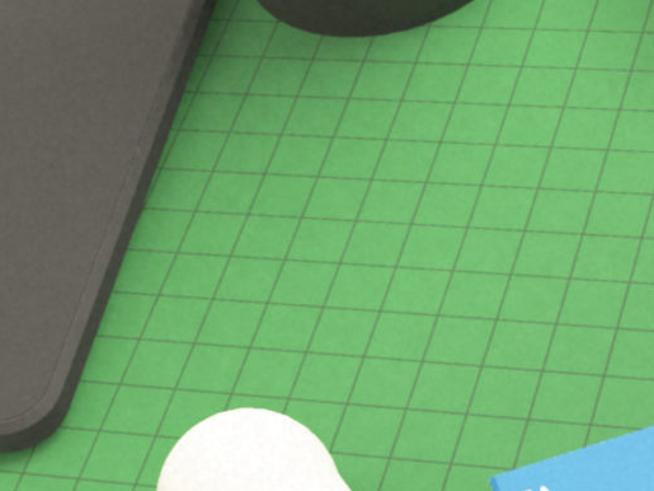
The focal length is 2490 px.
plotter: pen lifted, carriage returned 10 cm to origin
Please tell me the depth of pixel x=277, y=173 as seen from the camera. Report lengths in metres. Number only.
0.483

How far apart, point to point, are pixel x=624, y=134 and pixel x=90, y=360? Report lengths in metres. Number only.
0.109

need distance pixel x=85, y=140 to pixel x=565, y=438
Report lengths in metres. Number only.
0.123

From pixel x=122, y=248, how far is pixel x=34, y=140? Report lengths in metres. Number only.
0.035

